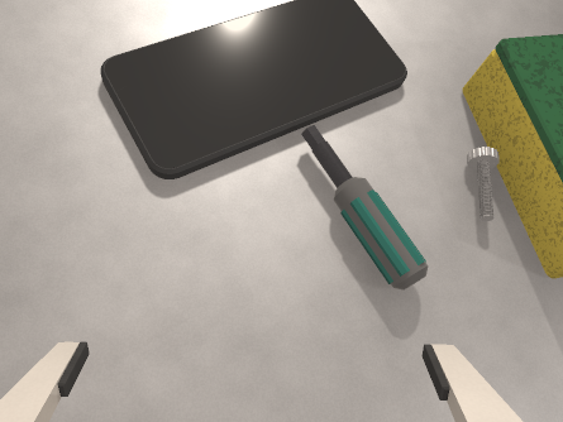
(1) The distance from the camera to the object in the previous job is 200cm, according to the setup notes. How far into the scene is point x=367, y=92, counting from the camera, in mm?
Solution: 256
